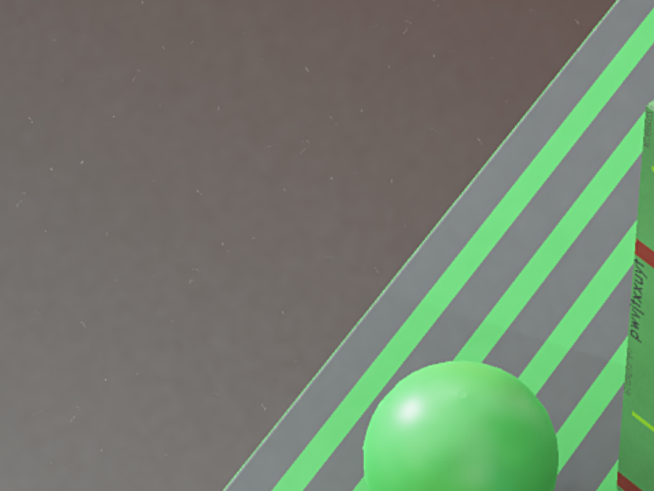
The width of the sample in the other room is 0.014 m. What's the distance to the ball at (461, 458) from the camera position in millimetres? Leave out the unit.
1115
